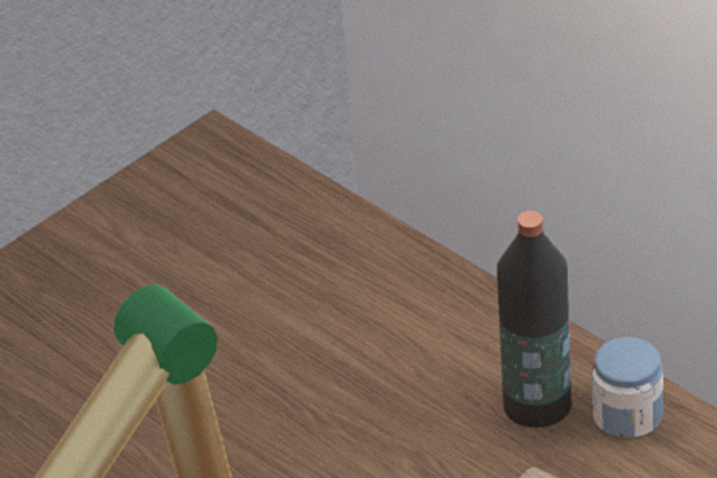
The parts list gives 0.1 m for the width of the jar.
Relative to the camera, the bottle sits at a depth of 5.02 m.
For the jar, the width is 0.1 m.
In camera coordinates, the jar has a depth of 5.07 m.
